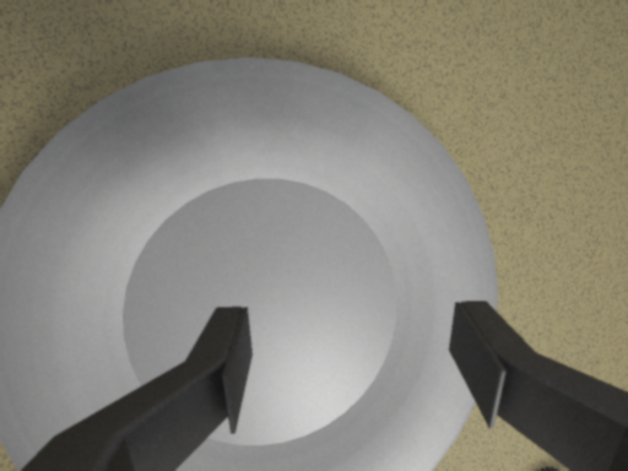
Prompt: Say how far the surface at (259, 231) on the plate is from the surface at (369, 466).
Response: 0.149 meters.

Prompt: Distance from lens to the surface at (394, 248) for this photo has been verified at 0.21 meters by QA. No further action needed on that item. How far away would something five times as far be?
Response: 1.05 meters.

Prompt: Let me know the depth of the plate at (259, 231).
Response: 0.194 meters.

